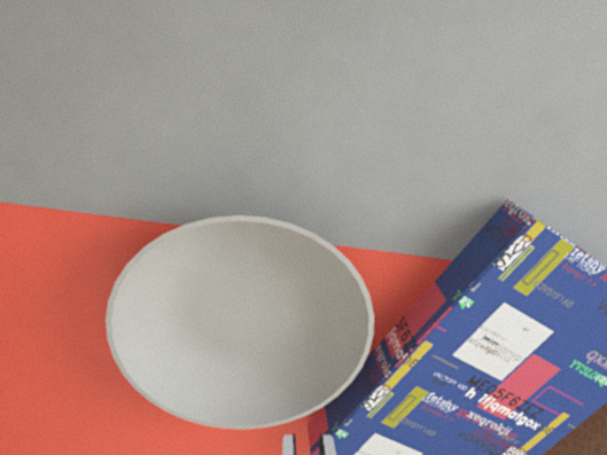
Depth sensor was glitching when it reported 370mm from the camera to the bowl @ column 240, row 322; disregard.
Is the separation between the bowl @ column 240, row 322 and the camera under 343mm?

yep

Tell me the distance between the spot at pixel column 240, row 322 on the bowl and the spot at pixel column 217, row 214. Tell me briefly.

Close to 73mm.

